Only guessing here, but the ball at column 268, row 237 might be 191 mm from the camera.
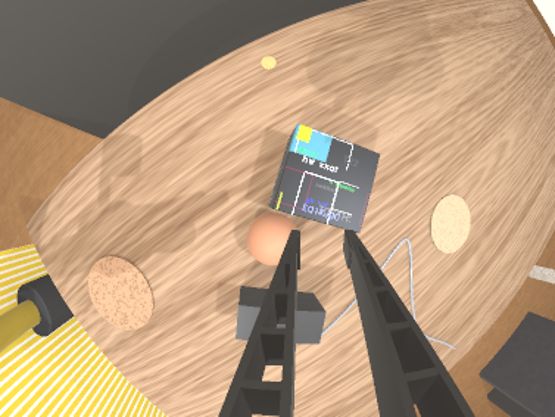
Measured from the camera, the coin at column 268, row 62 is 288 mm away.
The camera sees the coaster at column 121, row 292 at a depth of 280 mm.
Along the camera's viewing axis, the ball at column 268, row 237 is 244 mm out.
